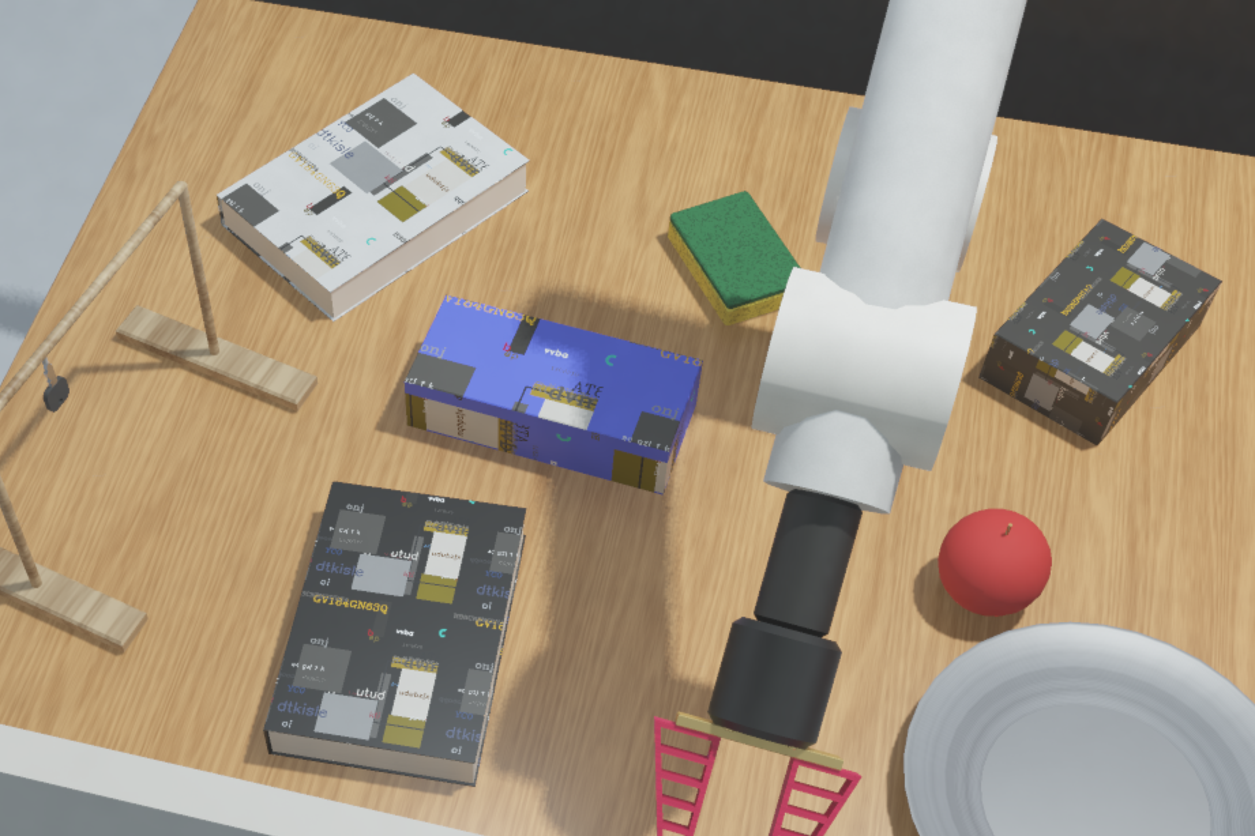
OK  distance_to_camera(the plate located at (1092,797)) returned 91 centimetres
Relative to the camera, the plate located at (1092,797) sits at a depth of 91 centimetres.
